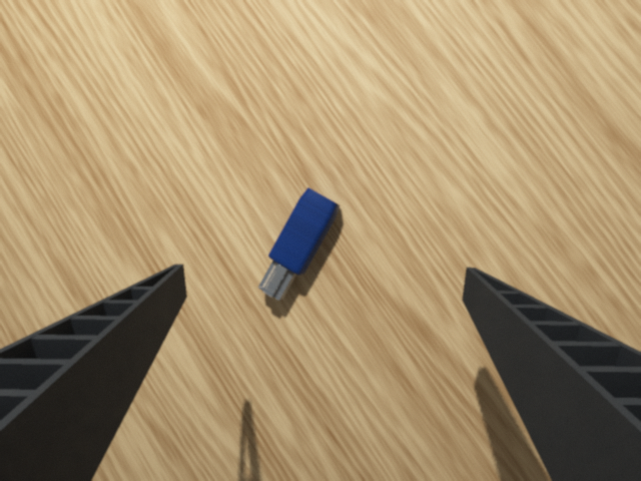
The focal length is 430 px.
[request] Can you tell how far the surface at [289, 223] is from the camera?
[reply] 7.5 inches.
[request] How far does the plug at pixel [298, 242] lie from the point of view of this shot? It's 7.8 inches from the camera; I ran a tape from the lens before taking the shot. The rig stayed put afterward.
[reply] The depth is 7.8 inches.
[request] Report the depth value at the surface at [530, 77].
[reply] It's 7.5 inches away.
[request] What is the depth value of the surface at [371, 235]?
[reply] The depth is 8 inches.
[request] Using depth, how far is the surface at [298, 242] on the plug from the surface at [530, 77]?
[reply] Straight line: 5 inches.
